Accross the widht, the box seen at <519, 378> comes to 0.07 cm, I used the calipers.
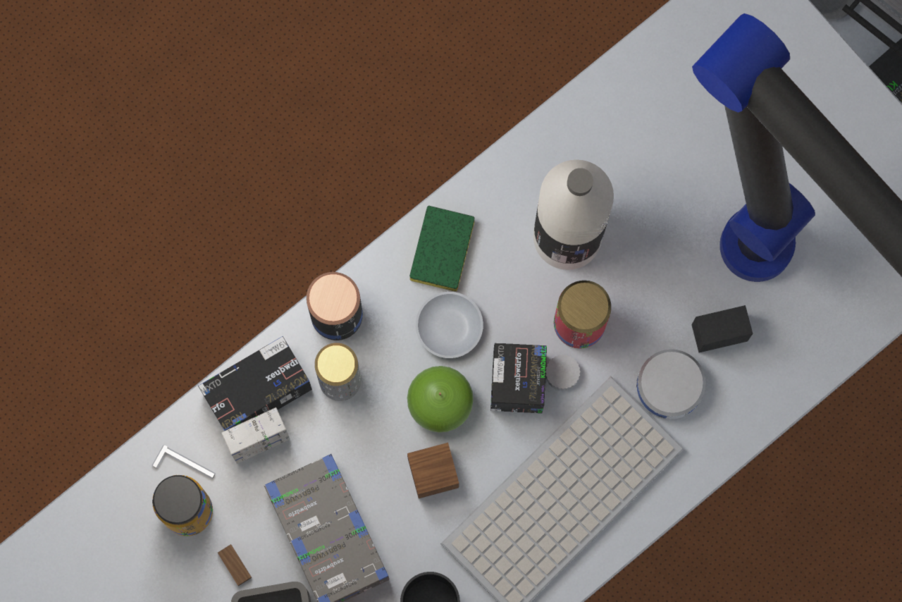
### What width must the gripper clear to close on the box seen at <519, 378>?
It looks closer to 0.07 m, so I'd double-check that 0.07 cm.

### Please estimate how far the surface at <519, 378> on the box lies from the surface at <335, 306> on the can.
approx. 0.25 m

